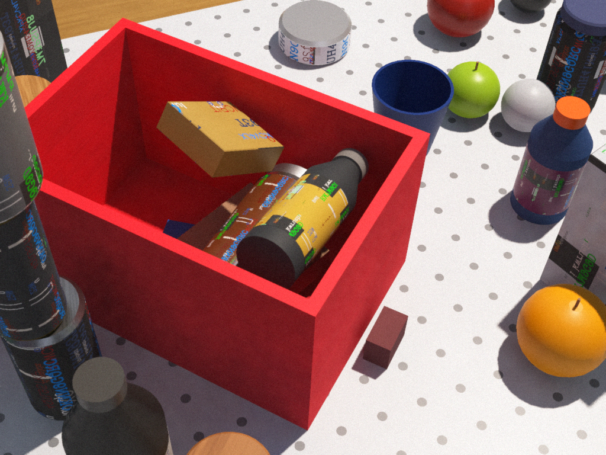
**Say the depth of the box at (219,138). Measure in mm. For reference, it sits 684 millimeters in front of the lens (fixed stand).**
684

